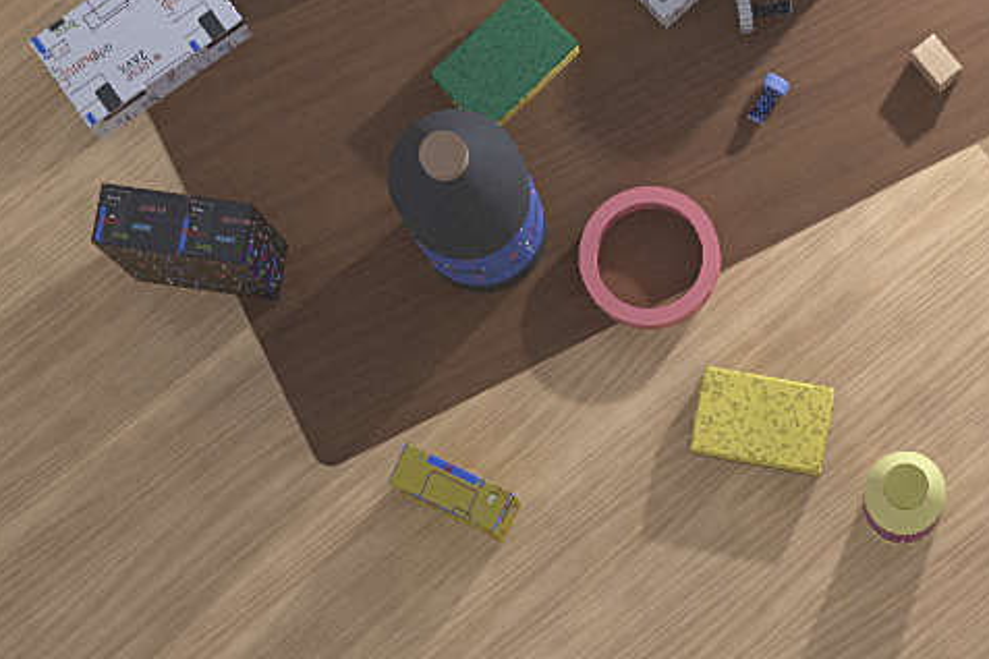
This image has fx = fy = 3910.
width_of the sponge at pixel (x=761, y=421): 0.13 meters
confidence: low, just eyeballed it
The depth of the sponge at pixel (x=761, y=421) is 2.73 meters.
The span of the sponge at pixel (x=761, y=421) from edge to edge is 0.06 meters.
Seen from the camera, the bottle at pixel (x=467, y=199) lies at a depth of 2.52 meters.
